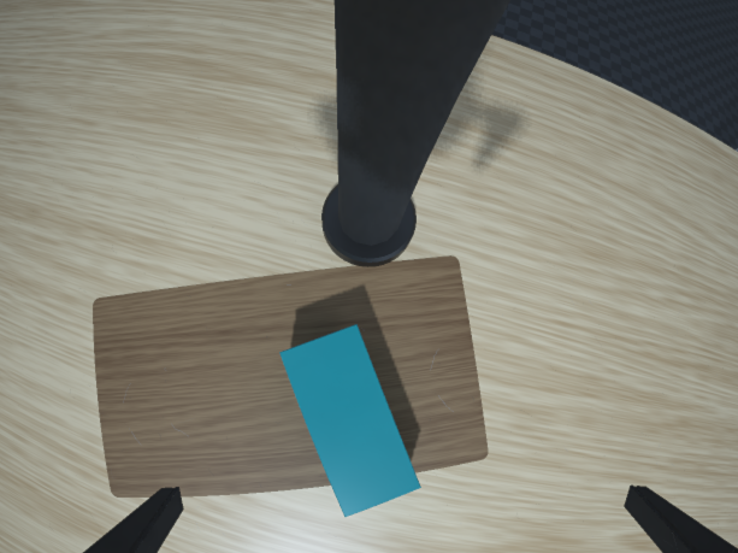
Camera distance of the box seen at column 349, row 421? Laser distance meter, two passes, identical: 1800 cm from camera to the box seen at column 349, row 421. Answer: That 1800 cm doesn't fit this picture. I'd estimate 32.3 cm.
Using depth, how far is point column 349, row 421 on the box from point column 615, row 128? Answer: approx. 47.7 cm
